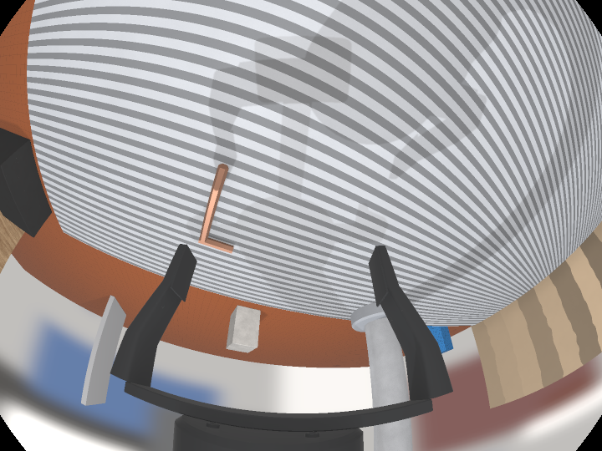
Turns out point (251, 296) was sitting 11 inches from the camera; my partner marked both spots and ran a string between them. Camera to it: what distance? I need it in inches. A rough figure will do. 11 inches
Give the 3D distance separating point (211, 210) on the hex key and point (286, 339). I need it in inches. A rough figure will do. 109 inches
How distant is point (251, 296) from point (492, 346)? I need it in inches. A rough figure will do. 30 inches
